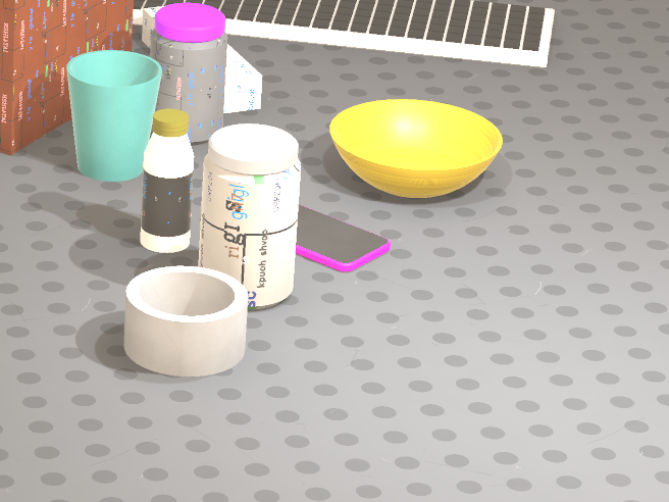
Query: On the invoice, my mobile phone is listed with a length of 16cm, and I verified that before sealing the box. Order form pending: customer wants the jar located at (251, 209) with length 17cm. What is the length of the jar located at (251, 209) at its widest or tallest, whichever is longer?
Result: About 13cm.
